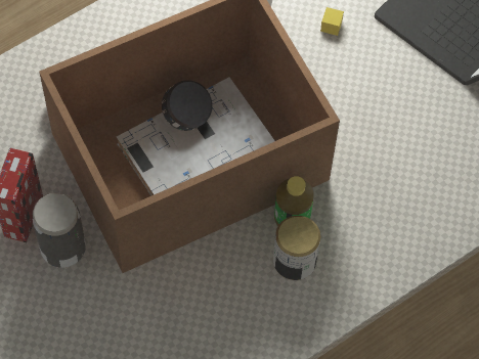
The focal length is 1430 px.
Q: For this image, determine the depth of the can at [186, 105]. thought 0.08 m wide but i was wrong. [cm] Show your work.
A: Actual size ≈ 8.8 cm
Opposite edges: (166, 119), (207, 92)
Size in the image = √((207 - 166)² + (119 - 92)²) = 49 px
Distance = focal length · actual size / size in the image = 1430 · 8.8 / 49 = 256.8 cm
